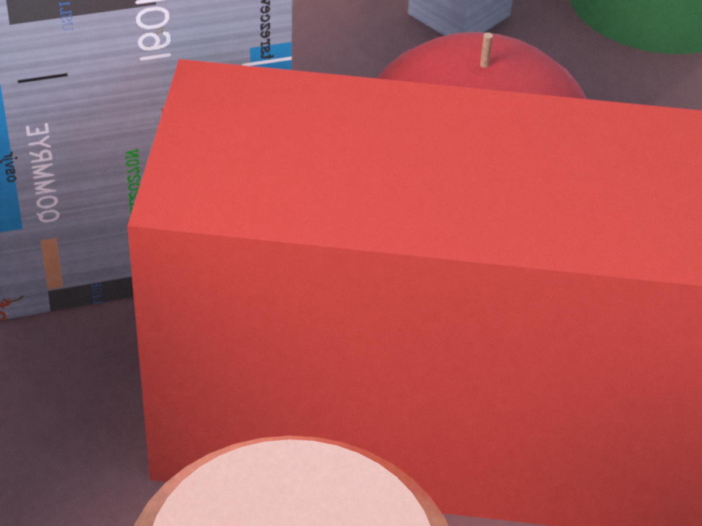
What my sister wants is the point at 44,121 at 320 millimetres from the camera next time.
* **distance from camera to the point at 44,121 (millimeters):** 415
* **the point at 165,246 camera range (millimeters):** 361
